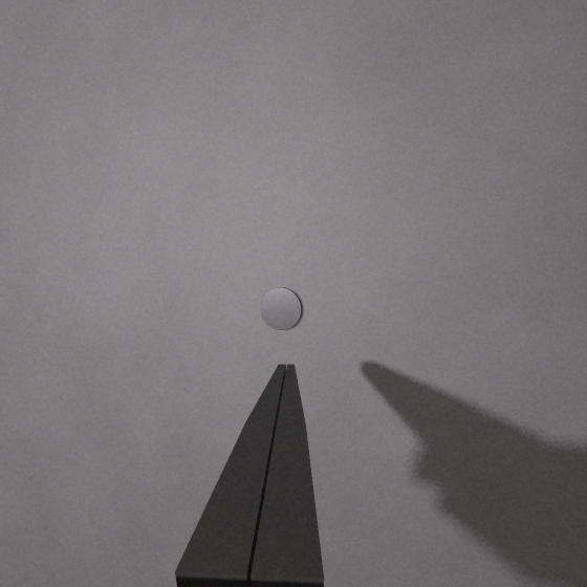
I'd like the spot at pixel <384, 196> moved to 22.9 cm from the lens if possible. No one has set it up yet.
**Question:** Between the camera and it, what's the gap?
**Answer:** about 19.3 cm

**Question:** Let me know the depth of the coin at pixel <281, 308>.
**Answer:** about 21.3 cm

